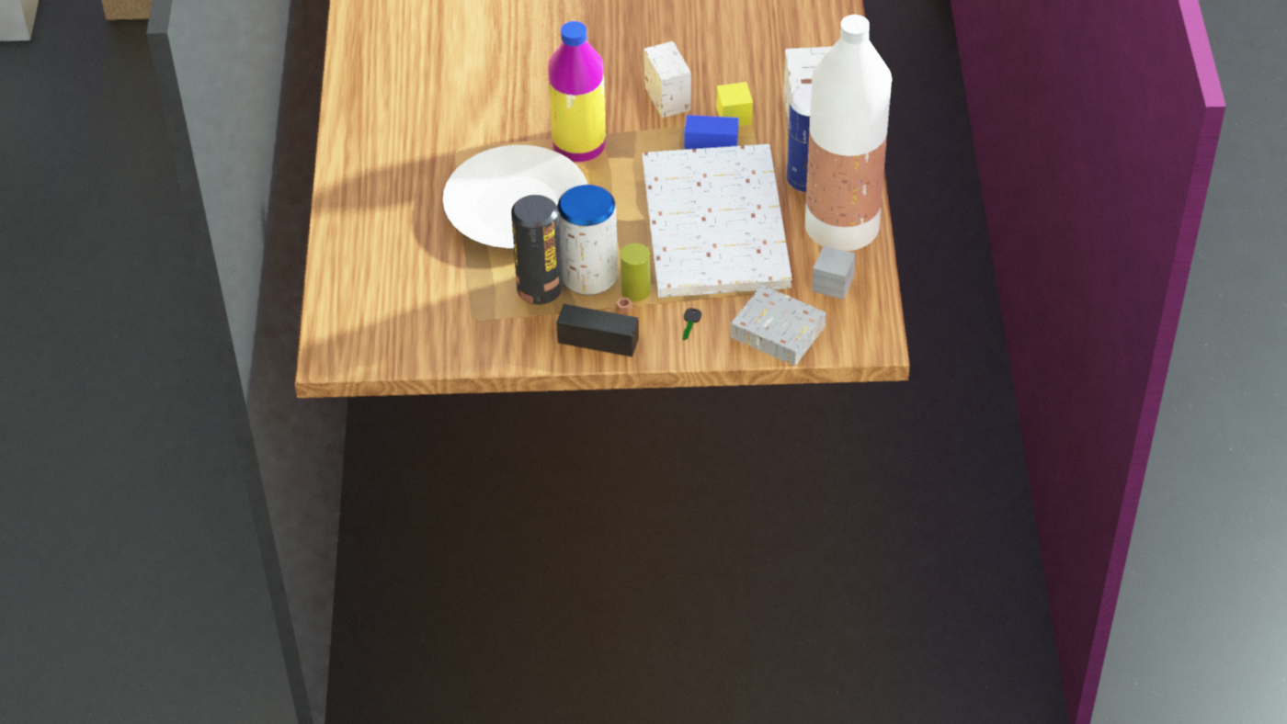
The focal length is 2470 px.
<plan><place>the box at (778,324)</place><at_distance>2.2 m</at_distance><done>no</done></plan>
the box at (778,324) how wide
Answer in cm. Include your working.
Distance from the camera ≈ 278.2 cm
Endpoints: (742, 309), (813, 340)
Size in the image = √((813 − 742)² + (340 − 309)²) = 77 px
Actual size = distance from the camera × size in the image / focal length = 278.2 × 77 / 2470 = 8.7 cm
